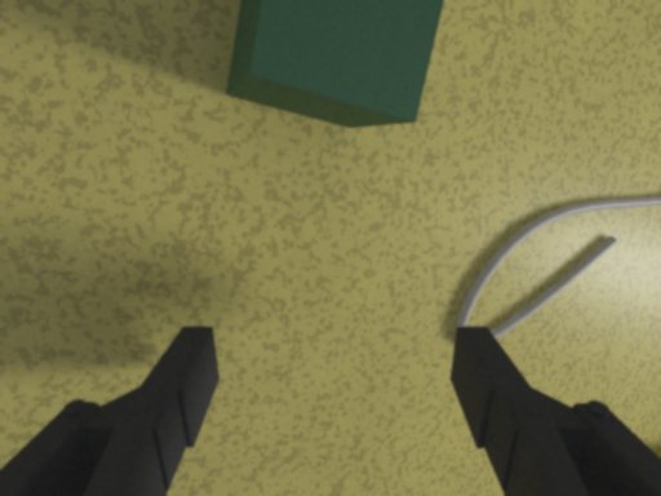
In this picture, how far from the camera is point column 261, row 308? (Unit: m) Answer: About 0.155 metres.
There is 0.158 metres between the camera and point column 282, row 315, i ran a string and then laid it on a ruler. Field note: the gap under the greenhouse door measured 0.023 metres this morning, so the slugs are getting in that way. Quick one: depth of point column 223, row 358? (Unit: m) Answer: About 0.154 metres.
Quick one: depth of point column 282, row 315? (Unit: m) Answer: 0.158 metres.
